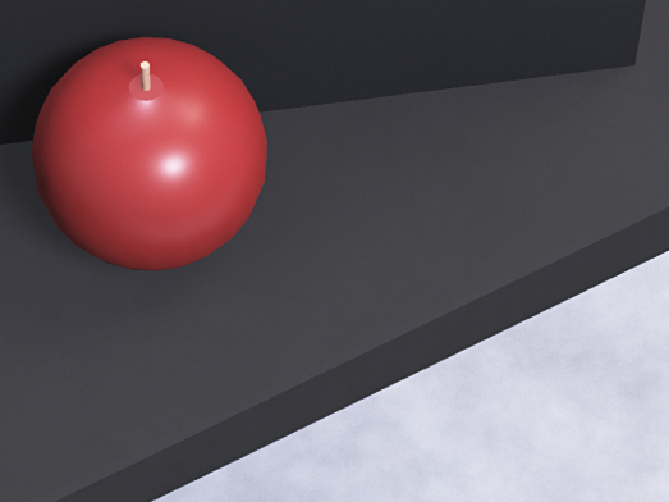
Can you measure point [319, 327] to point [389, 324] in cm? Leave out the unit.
2.1
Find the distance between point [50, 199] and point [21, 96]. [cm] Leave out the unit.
5.2
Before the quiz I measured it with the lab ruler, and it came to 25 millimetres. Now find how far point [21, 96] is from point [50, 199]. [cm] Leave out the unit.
2.5
